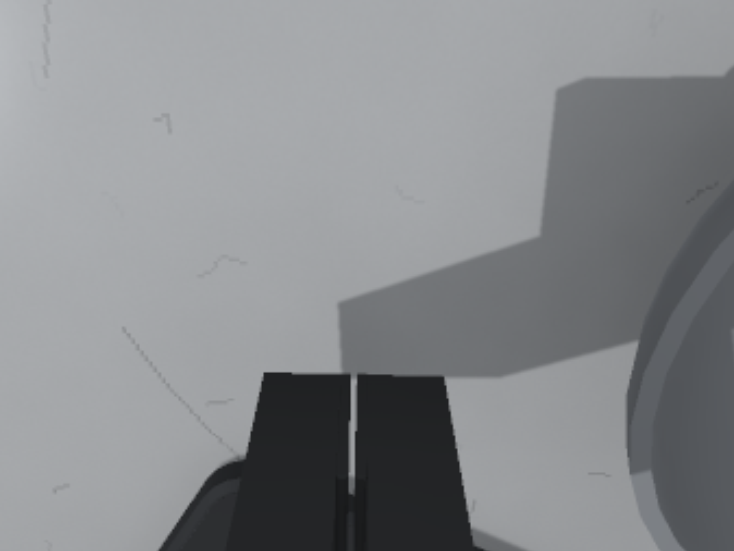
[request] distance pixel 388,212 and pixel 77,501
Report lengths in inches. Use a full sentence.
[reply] In the real scene, pixel 388,212 and pixel 77,501 are separated by 3.6 inches, point to point.
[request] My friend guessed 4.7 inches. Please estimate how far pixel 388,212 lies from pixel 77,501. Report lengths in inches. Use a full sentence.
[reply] Between pixel 388,212 and pixel 77,501, the distance is 3.6 inches.
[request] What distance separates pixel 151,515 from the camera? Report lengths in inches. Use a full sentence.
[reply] The range from the camera to pixel 151,515 is 6 inches.
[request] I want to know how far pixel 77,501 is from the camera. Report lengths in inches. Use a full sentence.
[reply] Pixel 77,501 sits 5.9 inches from the camera.
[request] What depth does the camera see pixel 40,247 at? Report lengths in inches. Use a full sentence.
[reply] The camera is separated from pixel 40,247 by 4.8 inches.
